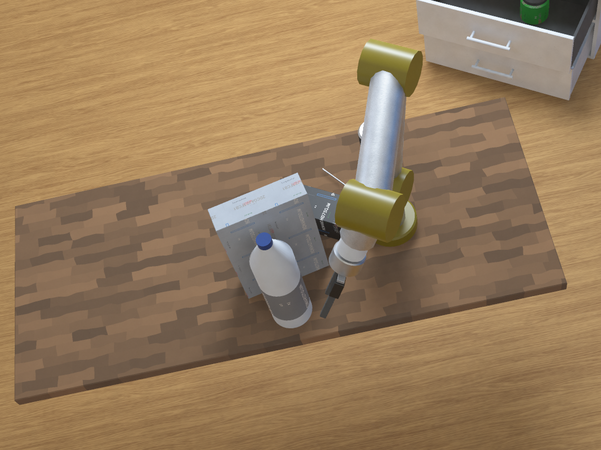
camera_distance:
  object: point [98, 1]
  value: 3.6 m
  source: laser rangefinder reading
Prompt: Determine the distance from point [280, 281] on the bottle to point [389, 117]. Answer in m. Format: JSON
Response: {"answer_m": 0.4}

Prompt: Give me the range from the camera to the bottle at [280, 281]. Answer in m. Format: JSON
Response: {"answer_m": 1.9}

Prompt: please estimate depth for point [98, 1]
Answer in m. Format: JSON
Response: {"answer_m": 3.6}

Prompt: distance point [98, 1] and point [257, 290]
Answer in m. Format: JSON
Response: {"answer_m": 1.9}

